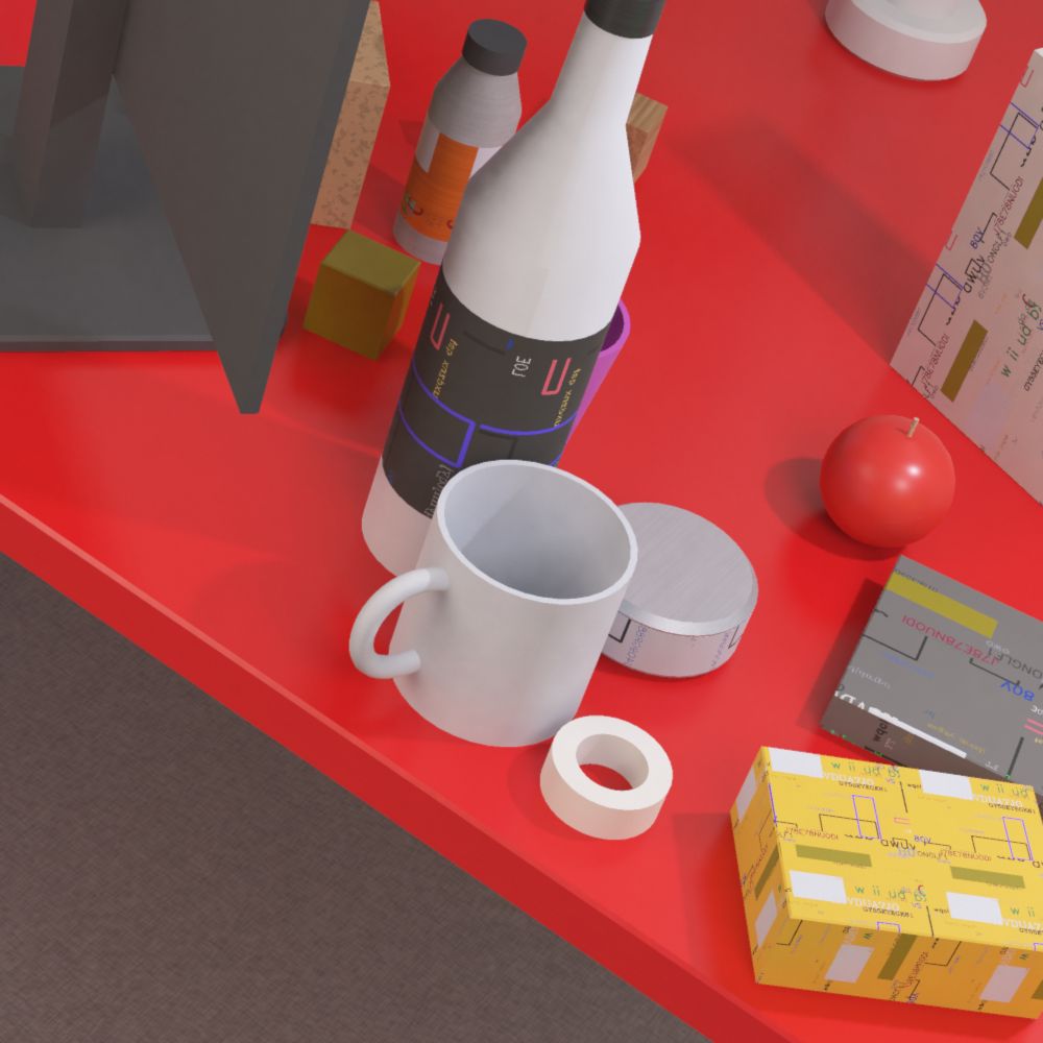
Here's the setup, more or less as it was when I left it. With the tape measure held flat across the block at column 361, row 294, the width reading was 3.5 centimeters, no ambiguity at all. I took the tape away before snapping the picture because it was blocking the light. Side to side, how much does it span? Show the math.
Actual size = 3.5 cm, as given
So the width is 3.5 cm.
